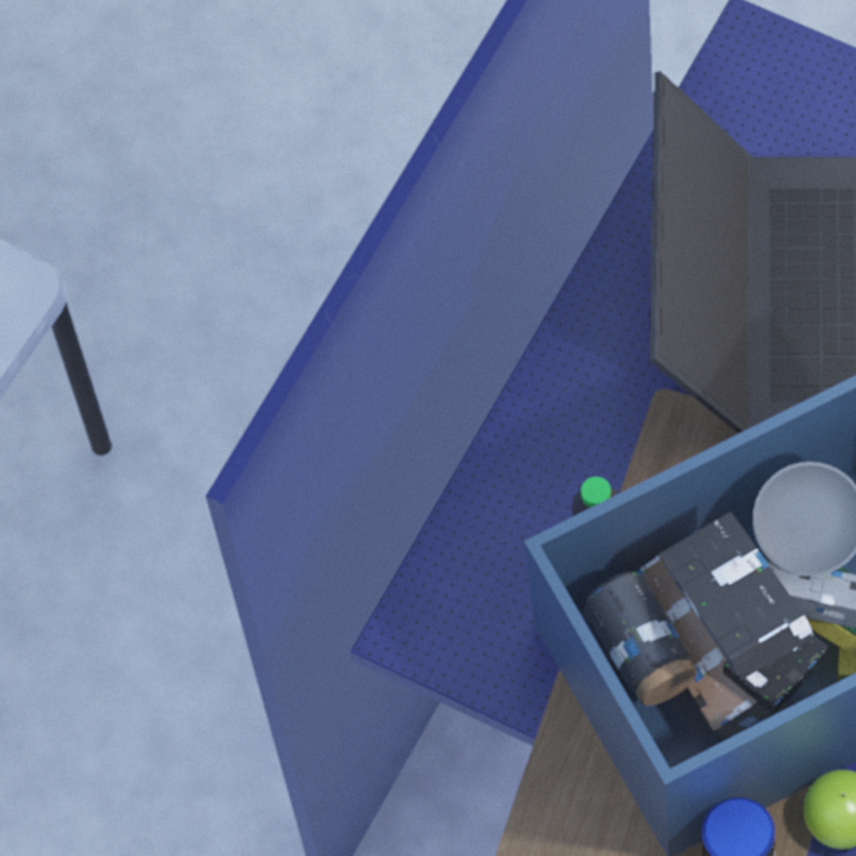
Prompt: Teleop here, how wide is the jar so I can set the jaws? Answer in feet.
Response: About 0.2 ft

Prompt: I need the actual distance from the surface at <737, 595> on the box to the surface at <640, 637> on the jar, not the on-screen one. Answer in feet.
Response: About 0.4 ft

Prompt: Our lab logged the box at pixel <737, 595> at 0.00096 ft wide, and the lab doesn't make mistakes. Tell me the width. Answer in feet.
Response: 0.00096 ft can't be right. It looks like about 0.3 ft.

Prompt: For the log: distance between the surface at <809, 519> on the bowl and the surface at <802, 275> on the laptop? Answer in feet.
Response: About 1.2 ft

